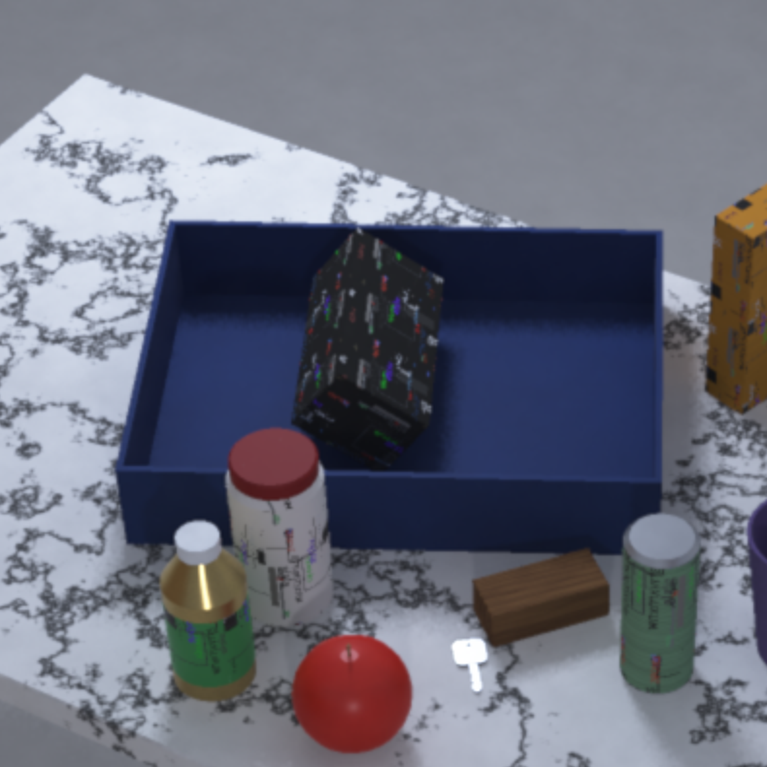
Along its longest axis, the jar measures 0.5 ft.
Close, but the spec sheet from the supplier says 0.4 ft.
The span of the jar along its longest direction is 0.4 ft.
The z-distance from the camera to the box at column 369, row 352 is 5.4 ft.
